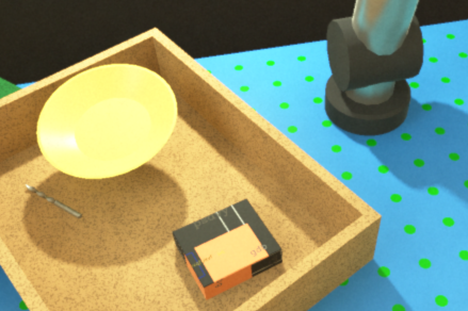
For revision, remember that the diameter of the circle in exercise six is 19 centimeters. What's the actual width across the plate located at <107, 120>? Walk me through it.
Depth ≈ 64.0 cm
Endpoints: (41, 149), (173, 92)
Size in pixels = √((173 − 41)² + (149 − 92)²) = 144 px
Focal length ≈ 590 px
Real size = depth × size in pixels ÷ focal length = 64.0 × 144 ÷ 590 = 15.6 cm
